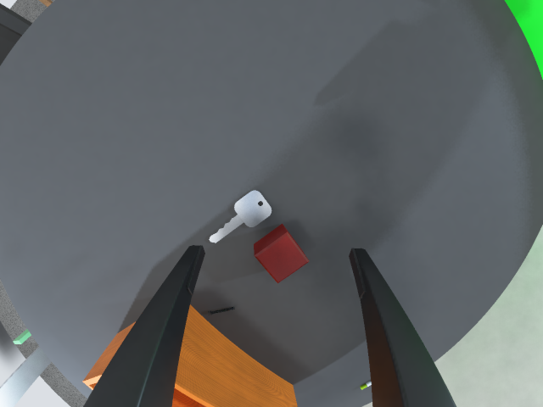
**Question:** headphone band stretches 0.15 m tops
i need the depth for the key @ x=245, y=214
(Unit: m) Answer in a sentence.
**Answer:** I'd estimate 0.17 m.

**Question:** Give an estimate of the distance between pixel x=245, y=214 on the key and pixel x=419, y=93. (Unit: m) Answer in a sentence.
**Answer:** It's about 0.22 m.

